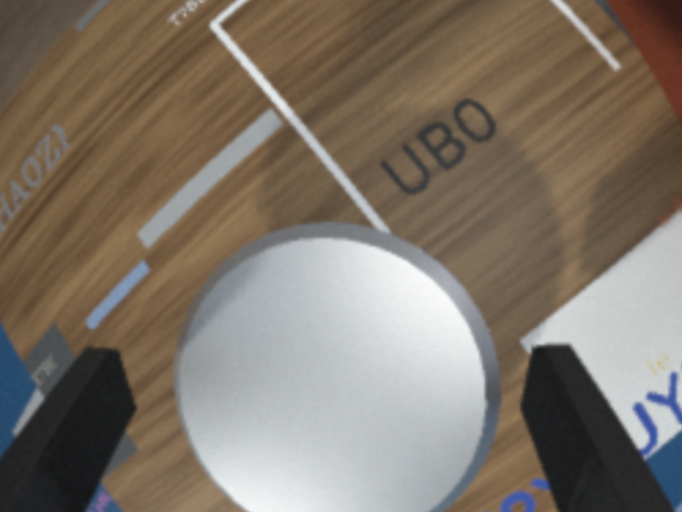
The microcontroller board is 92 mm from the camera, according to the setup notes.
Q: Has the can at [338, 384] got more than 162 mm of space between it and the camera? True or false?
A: false
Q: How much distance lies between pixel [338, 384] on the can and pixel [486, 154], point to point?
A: 79 mm
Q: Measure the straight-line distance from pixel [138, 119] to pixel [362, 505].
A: 144 mm
